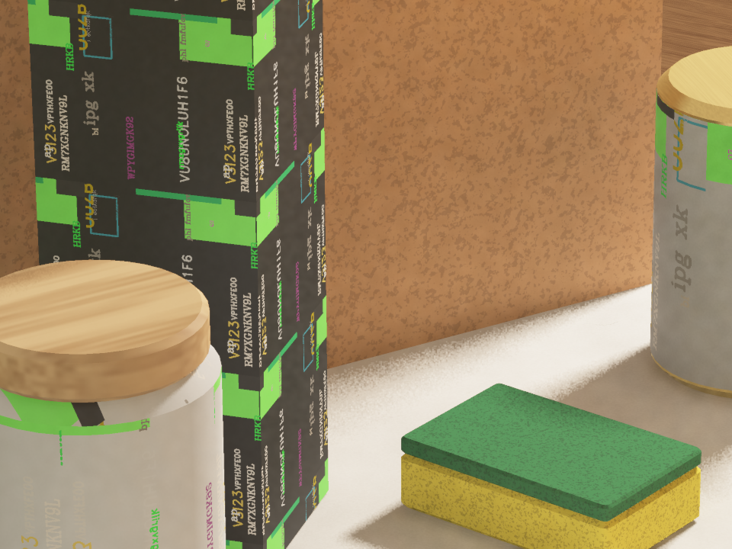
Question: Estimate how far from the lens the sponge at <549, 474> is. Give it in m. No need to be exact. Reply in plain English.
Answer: Close to 1.28 m.

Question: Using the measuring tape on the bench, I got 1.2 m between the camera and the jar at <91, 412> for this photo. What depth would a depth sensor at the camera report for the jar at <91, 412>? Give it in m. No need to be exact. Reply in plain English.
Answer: That's 1.2 m.

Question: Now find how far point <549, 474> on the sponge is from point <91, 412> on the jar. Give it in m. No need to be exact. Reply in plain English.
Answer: I get 0.25 m.

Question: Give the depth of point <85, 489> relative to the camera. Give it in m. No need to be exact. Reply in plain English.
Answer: 1.21 m from the camera.

